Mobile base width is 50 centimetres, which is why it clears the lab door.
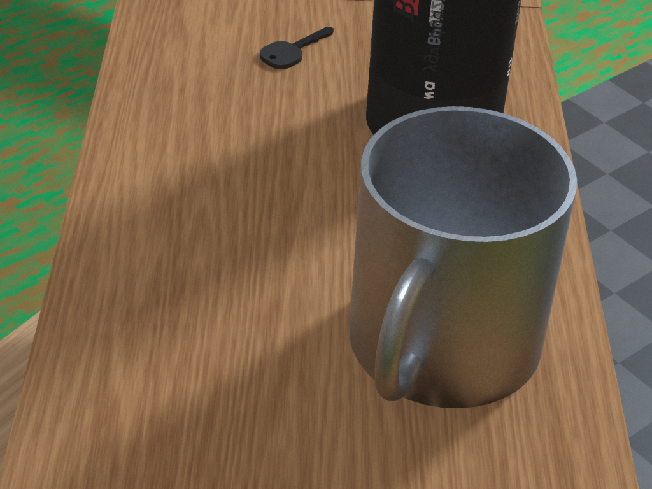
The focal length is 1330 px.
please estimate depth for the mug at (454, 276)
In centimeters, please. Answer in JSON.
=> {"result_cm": 53.3}
